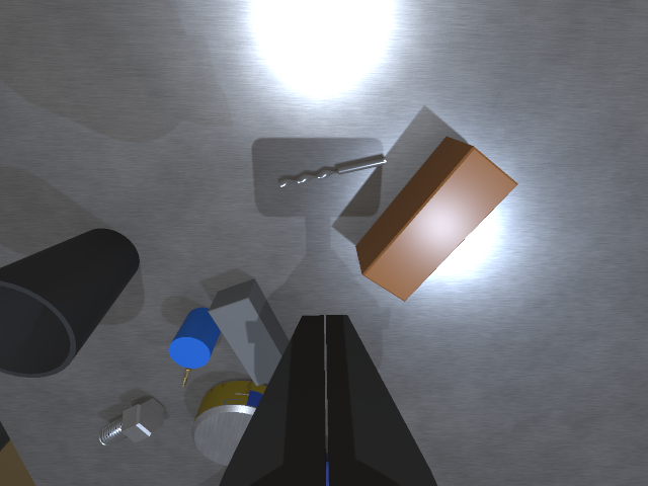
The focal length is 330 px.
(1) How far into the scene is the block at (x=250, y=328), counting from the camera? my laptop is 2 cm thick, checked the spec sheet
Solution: 25.6 cm.
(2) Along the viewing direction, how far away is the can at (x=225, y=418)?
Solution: 29 cm.
